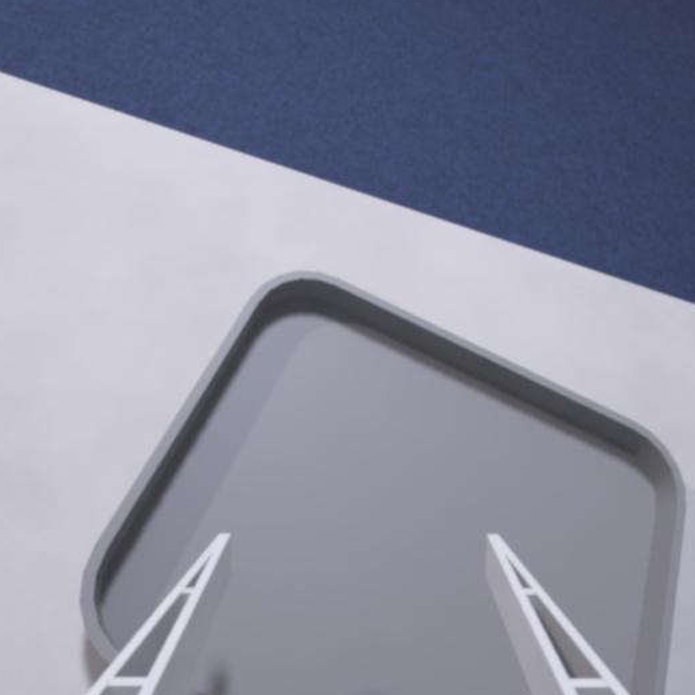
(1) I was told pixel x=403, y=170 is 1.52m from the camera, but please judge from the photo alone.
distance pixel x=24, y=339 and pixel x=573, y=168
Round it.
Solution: Straight line: 1.45m.
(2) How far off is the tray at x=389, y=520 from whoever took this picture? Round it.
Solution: Close to 0.22m.
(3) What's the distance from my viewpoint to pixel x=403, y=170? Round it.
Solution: It's 1.33m away.
